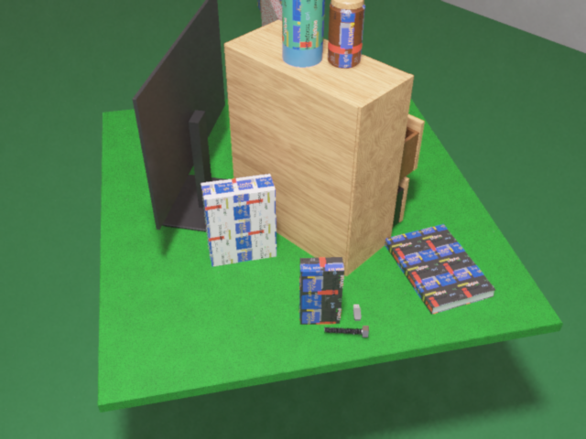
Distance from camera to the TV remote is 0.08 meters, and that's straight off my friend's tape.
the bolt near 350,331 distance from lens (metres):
1.4
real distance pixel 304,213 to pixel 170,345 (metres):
0.43
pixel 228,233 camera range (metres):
1.51
